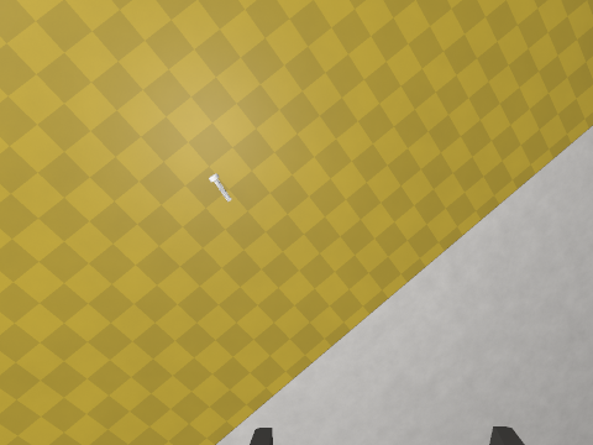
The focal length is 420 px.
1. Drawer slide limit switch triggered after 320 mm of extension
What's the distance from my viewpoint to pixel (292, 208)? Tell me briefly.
Around 351 mm.
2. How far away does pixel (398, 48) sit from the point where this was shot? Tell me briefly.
Close to 337 mm.
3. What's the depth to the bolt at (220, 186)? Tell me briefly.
It's about 329 mm away.
